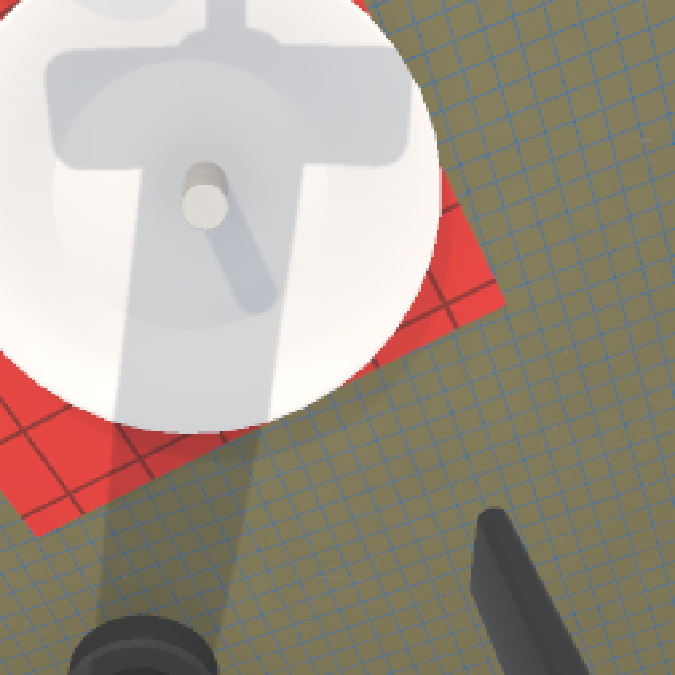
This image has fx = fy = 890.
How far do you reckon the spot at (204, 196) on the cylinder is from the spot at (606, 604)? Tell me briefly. Roughly 35.2 cm in a straight line.
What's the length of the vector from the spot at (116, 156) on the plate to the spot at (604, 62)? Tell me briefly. About 23 cm, straight-line.
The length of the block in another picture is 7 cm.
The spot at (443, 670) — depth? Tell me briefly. Roughly 55.6 cm from the viewpoint.
